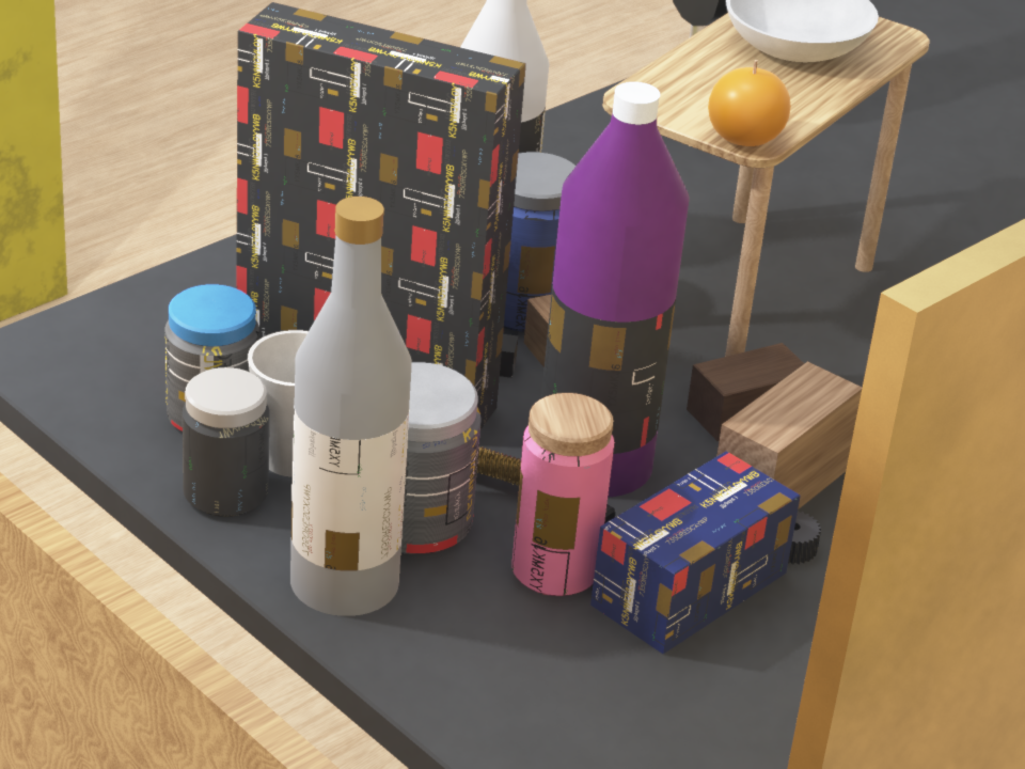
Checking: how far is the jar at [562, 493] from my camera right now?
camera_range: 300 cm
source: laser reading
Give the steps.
Distance from the camera = 300.0 cm (from the question)
So the depth is 300.0 cm.
